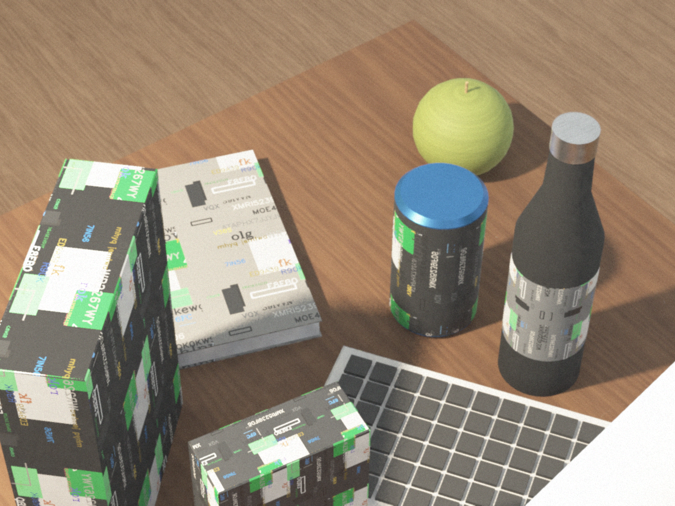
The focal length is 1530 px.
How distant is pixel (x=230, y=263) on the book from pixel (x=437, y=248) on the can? 7.1 inches.
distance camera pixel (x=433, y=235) 41.5 inches.
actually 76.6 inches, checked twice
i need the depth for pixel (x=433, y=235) 76.6 inches.
